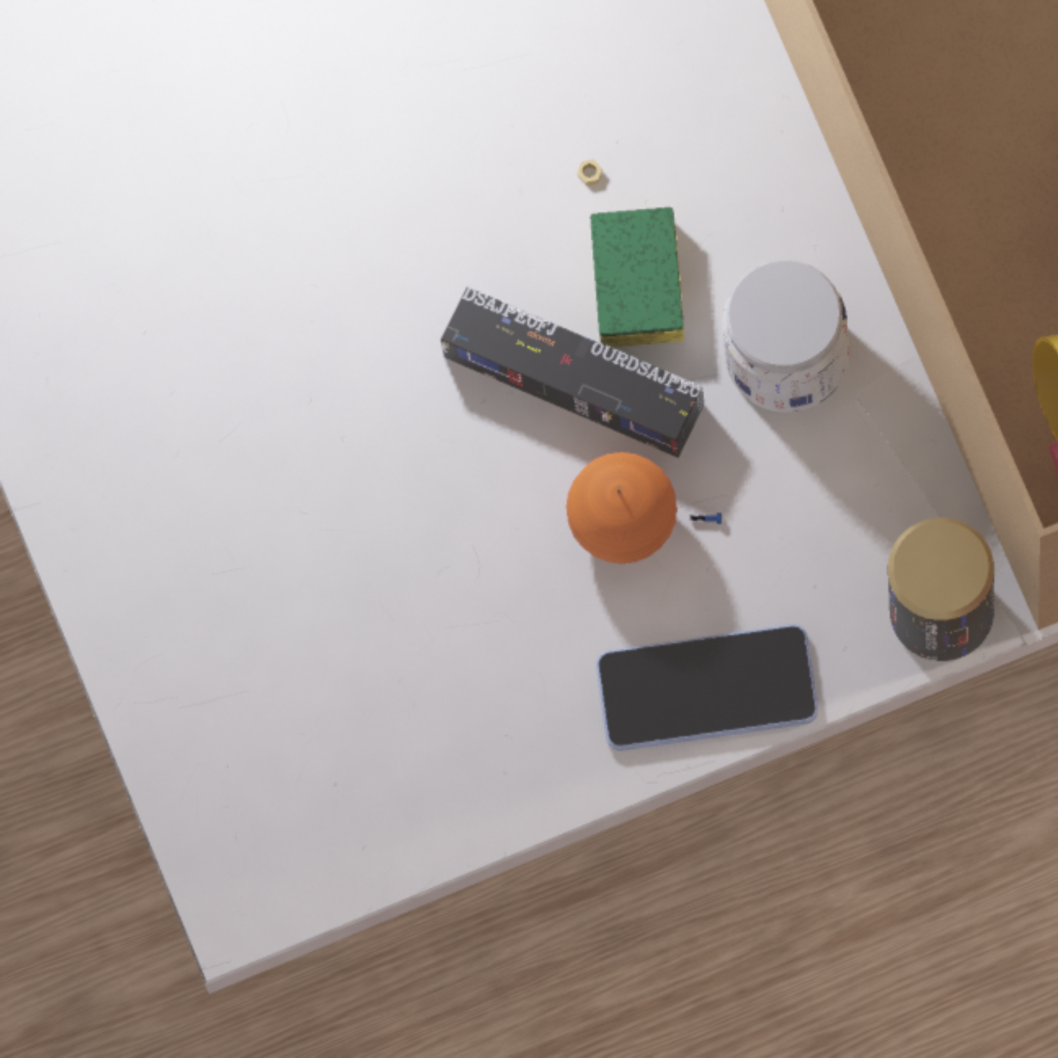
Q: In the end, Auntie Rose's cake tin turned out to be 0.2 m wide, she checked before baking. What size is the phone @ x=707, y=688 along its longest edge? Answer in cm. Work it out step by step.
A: Depth ≈ 544.0 cm
Opposite edges: (600, 702), (812, 672)
Apparent span = √((812 - 600)² + (702 - 672)²) = 214 px
Focal length ≈ 7750 px
Actual span = depth × apparent span / focal length = 544.0 × 214 / 7750 = 15.0 cm
